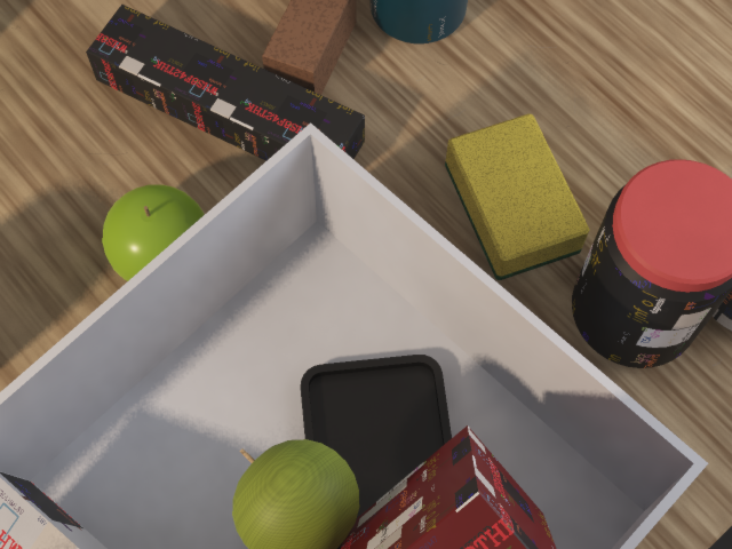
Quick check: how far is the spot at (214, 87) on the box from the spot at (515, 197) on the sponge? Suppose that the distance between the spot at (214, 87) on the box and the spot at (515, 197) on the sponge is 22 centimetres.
22 centimetres
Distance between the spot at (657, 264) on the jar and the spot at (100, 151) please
40 centimetres
